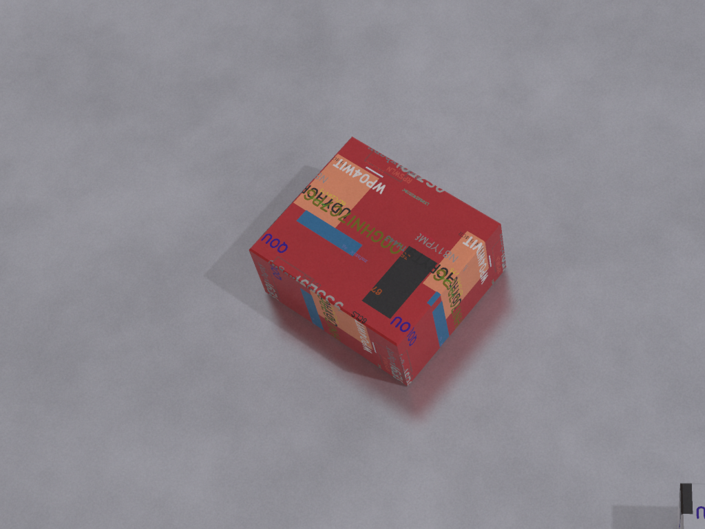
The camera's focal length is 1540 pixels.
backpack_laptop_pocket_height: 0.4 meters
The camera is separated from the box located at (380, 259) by 0.64 meters.
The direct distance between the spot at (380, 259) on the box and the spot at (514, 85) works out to 0.13 meters.
